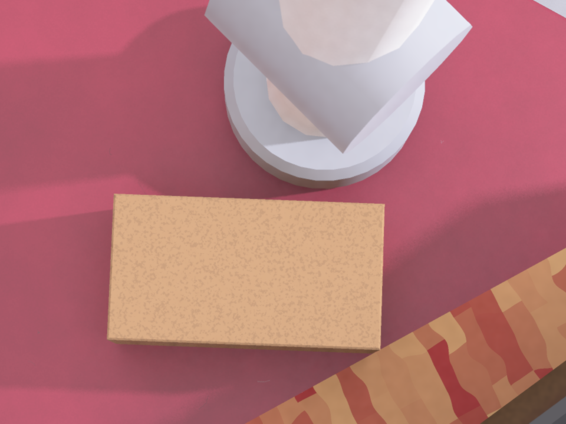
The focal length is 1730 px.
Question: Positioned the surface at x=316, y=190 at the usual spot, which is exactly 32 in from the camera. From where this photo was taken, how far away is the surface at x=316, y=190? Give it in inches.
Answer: 32 in

